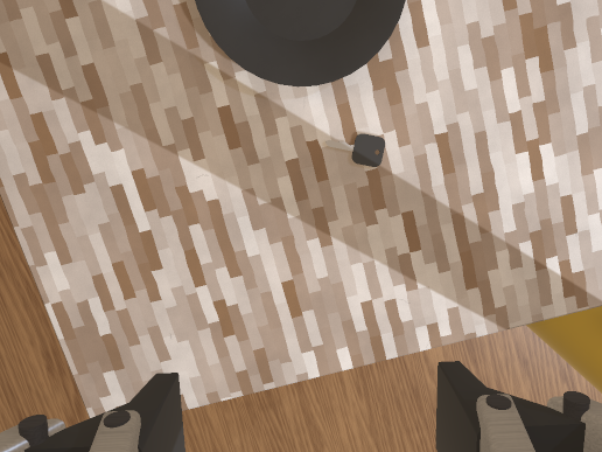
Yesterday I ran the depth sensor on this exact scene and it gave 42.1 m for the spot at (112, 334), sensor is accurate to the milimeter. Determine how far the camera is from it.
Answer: About 42.1cm, going by the photo. Is 42.1 m a typo?
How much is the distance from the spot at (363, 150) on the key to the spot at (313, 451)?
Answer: About 95.3cm
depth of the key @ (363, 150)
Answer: About 38.2cm
